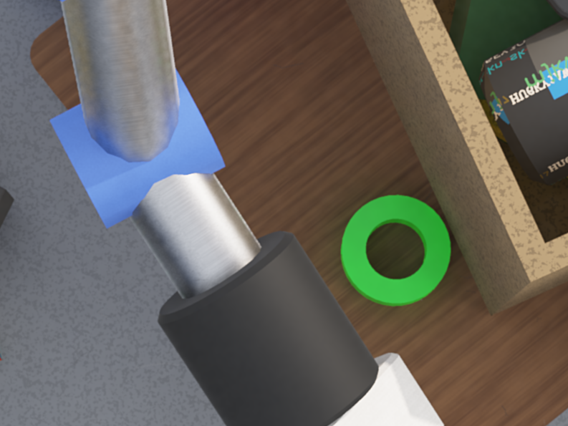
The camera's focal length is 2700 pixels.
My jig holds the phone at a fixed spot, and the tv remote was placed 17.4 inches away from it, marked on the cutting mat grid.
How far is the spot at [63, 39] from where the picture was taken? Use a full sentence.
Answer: Seen from the camera, the spot at [63, 39] lies at a depth of 56.7 inches.
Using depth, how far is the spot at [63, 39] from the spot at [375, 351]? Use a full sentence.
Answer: Measured in 3D, the distance from the spot at [63, 39] to the spot at [375, 351] is 9.2 inches.
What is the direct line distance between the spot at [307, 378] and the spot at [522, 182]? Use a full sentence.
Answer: The Euclidean distance from the spot at [307, 378] to the spot at [522, 182] measures 11 inches.
